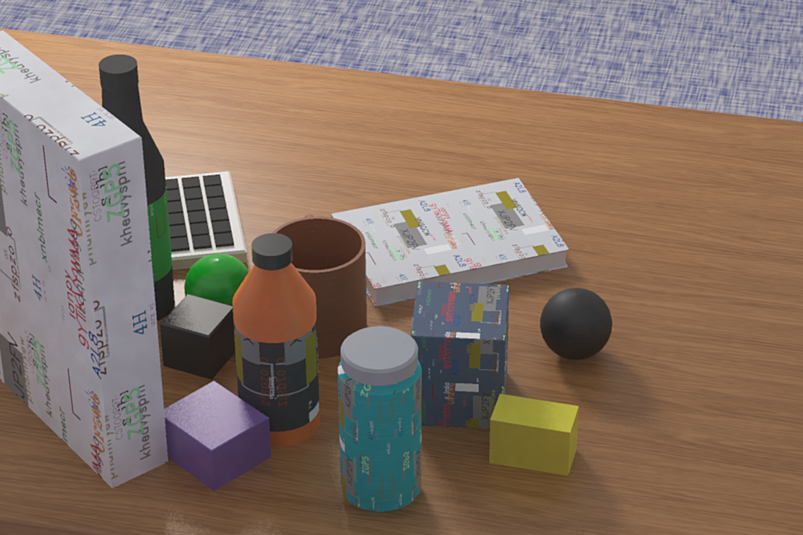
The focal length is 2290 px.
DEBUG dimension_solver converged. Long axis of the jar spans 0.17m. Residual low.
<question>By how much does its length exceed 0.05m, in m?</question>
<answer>0.12m</answer>
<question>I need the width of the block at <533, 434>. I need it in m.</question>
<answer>0.08m</answer>
